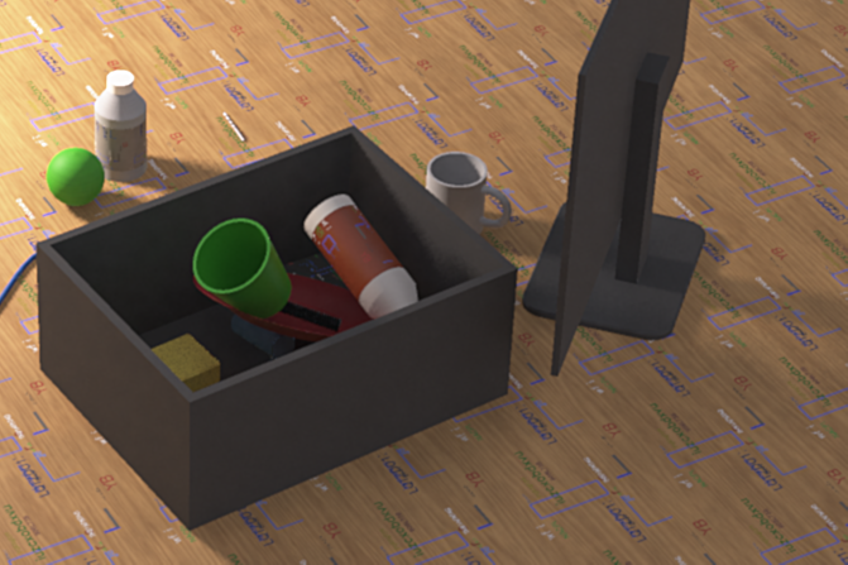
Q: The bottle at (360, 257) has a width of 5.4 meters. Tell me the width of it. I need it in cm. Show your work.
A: 5.4 meters can't be right, so I'll go by the picture.
Depth ≈ 338.0 cm
Edges: (339, 275), (383, 242)
Size in pixels = sqrt((383 - 339)^2 + (275 - 242)^2) = 55 px
Focal length ≈ 3220 px
Real size = depth * size in pixels / focal length = 338.0 * 55 / 3220 = 5.8 cm
